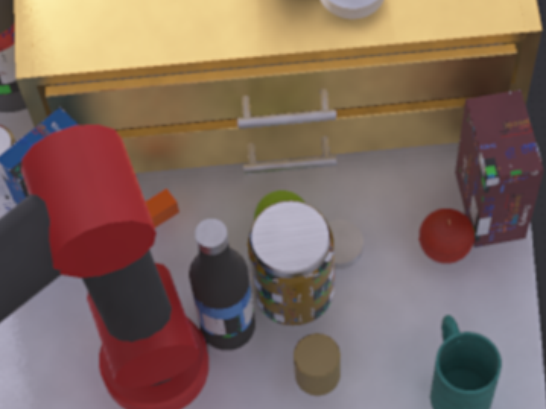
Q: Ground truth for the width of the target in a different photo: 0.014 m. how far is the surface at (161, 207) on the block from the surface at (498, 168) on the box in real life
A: About 0.39 m.
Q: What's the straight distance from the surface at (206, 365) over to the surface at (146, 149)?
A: About 0.25 m.
